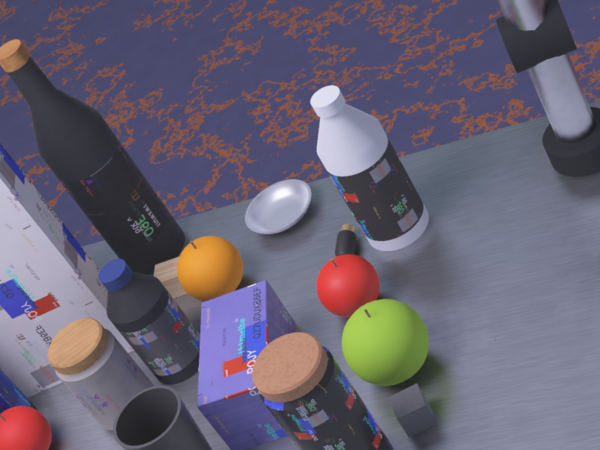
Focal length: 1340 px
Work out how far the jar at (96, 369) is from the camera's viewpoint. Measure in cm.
127.4cm
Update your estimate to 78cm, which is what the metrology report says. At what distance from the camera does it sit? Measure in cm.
78cm
